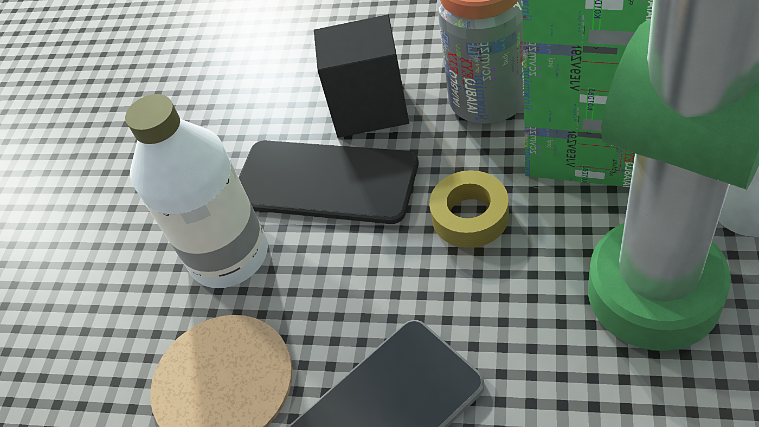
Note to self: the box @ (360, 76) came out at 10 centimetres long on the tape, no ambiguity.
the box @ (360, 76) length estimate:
10 centimetres
